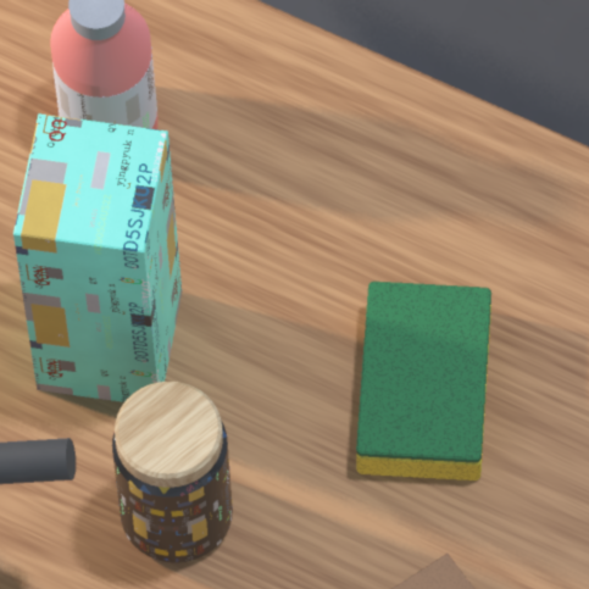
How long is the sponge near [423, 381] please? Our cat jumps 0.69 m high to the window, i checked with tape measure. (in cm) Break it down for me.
Distance from the camera: about 280.0 cm
Opposite edges: (417, 476), (429, 285)
Span in pixels = sqrt((429 - 417)^2 + (476 - 285)^2) = 191 px
Focal length: about 5130 px
True span = distance from the camera * span in pixels / focal length = 280.0 * 191 / 5130 = 10.4 cm
